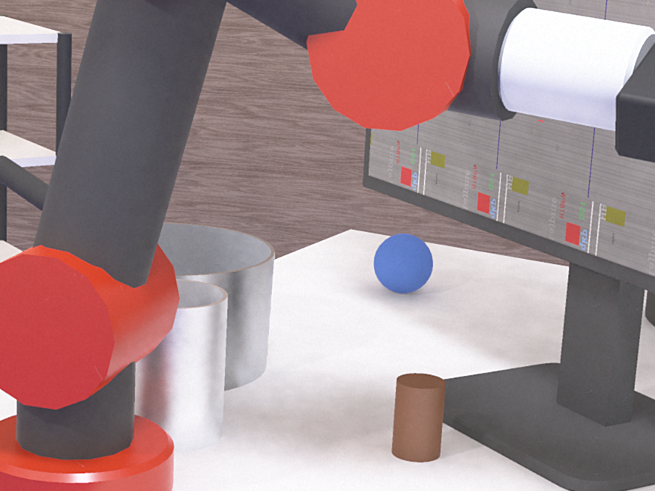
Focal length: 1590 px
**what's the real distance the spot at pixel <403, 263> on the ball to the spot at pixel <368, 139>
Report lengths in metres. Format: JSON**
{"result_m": 0.161}

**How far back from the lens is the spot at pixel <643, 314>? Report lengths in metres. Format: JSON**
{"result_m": 1.49}

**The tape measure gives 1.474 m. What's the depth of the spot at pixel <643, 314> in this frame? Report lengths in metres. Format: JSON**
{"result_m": 1.474}

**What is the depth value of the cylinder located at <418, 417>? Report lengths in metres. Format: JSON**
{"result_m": 1.077}

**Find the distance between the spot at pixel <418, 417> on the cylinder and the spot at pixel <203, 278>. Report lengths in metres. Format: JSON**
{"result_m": 0.201}

